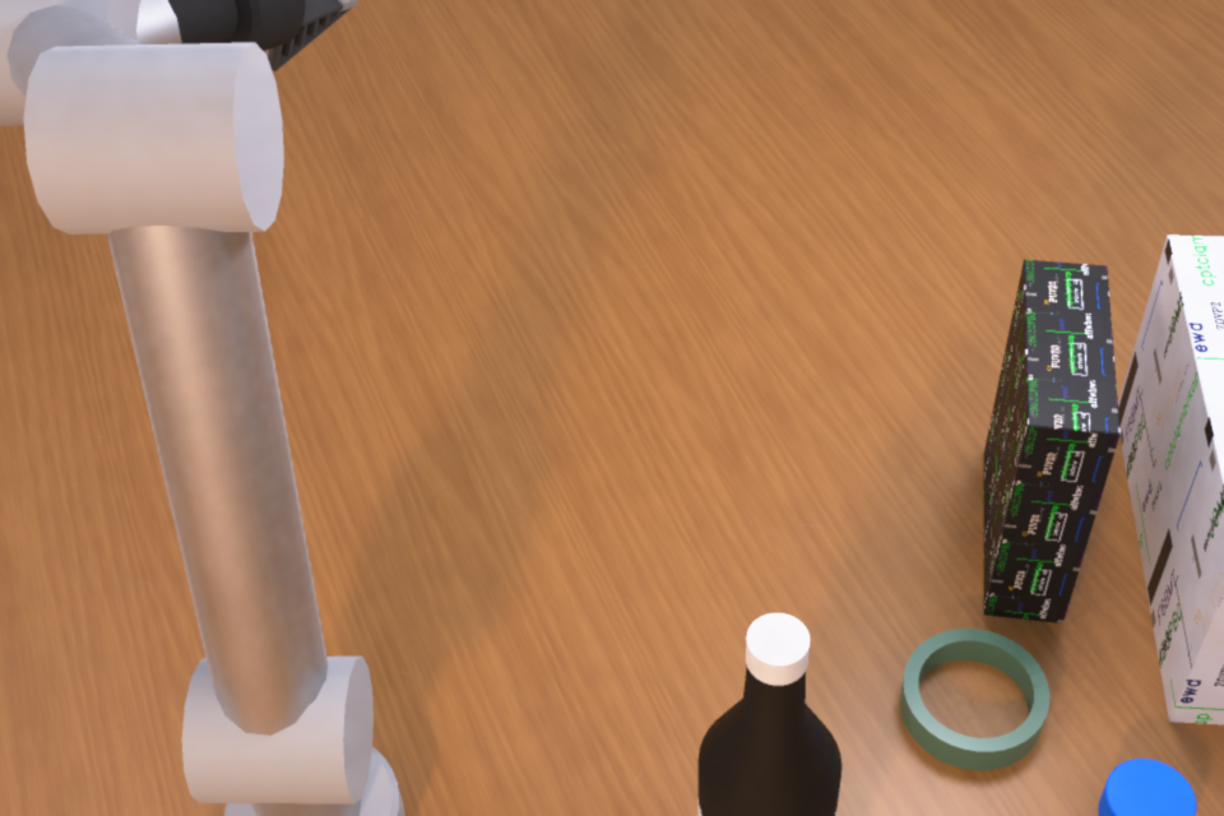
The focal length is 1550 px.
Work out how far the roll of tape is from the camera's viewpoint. 1007 mm
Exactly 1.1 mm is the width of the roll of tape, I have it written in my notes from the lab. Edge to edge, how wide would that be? About 95 mm, going by the photo. Is 1.1 mm a typo?
